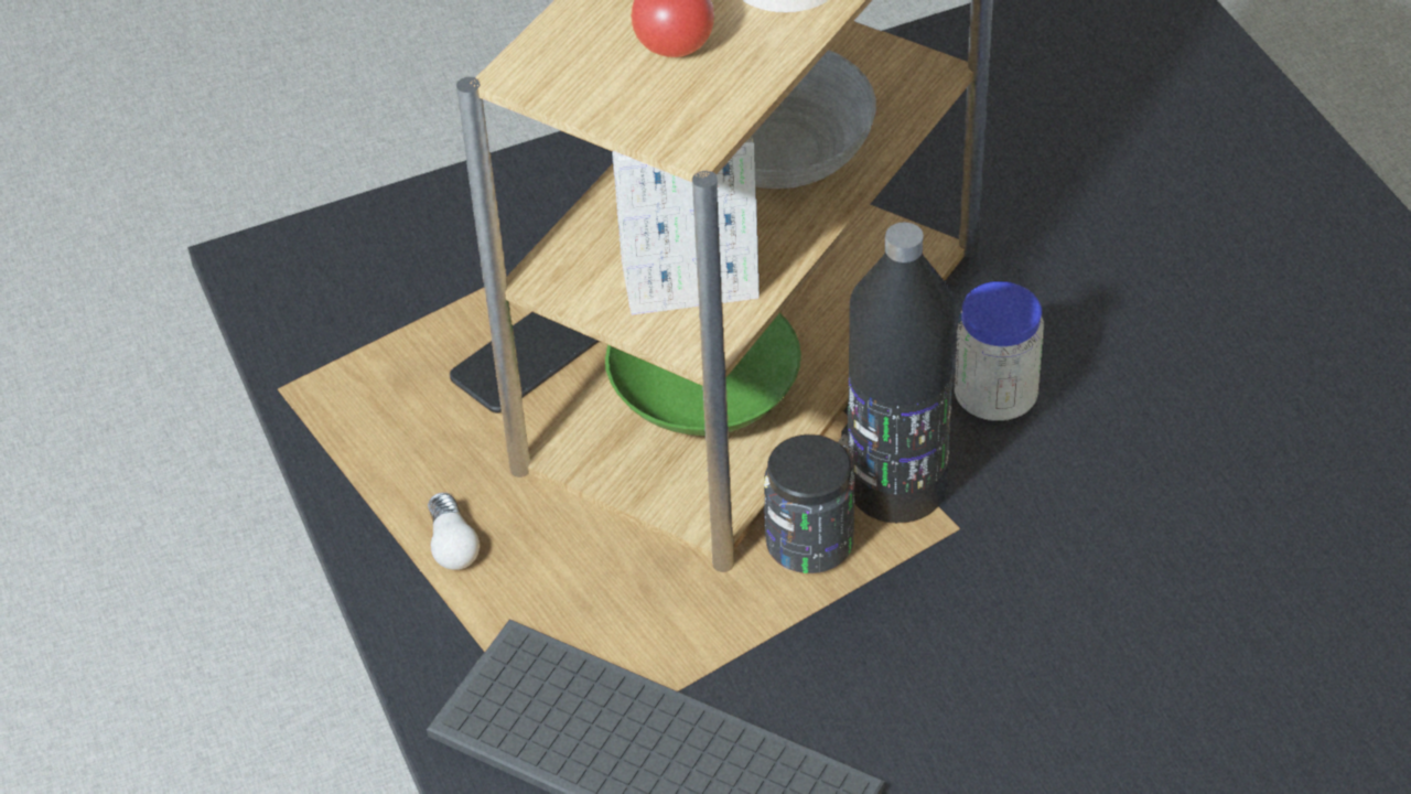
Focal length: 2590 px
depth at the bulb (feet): 7.4
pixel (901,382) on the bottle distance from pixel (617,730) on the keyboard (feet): 1.2
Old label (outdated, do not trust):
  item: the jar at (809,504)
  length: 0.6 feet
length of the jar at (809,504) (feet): 0.4
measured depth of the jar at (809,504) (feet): 7.2
